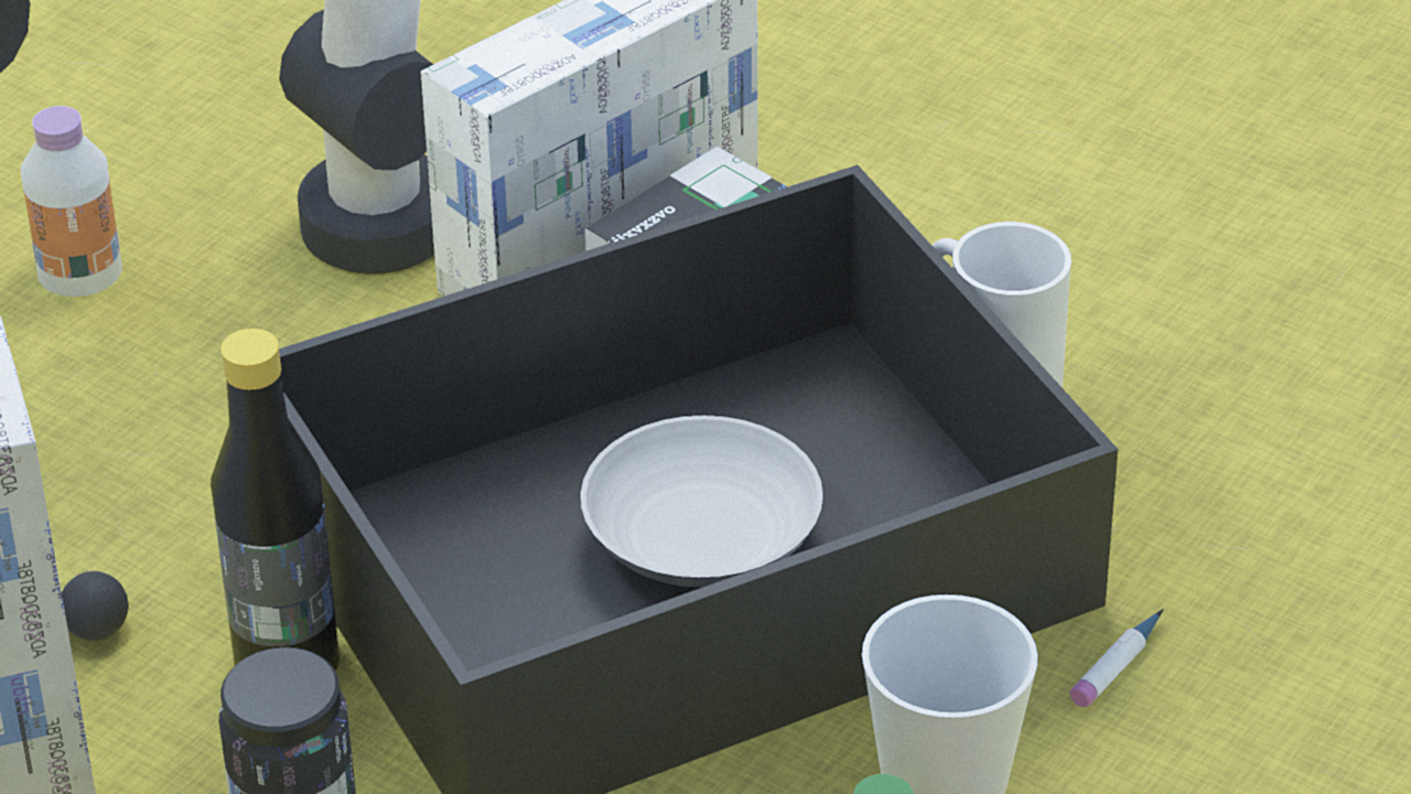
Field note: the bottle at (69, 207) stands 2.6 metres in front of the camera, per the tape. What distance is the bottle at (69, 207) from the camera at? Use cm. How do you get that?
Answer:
Distance ≈ 260.0 cm (as stated)
There's nothing to calculate: the depth is 260.0 cm.
